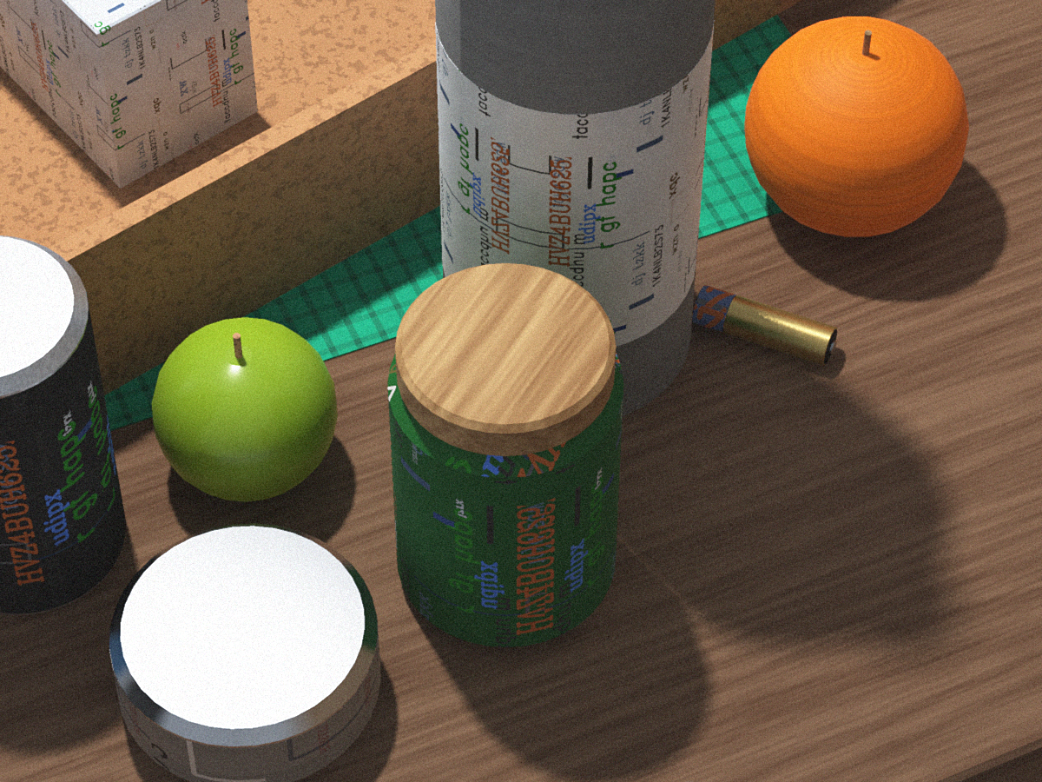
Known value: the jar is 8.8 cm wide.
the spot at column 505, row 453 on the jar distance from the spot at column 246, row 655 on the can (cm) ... 13.7
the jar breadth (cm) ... 8.8
